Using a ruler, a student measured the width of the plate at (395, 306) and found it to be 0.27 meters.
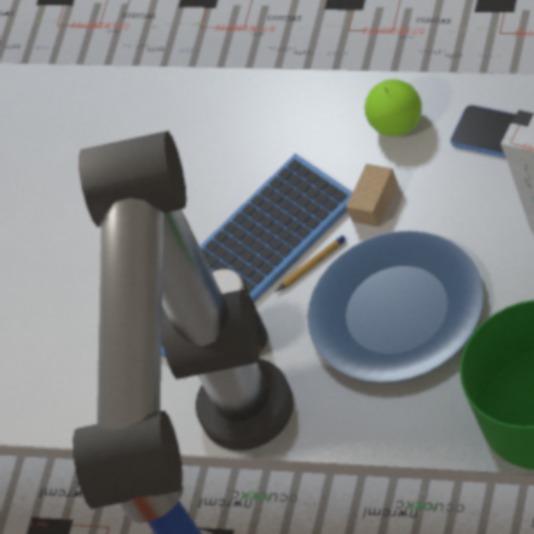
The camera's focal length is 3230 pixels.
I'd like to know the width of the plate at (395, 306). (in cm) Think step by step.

Actual size ~ 27.0 cm (as stated)
No estimate is needed, so the answer is 27.0 cm.
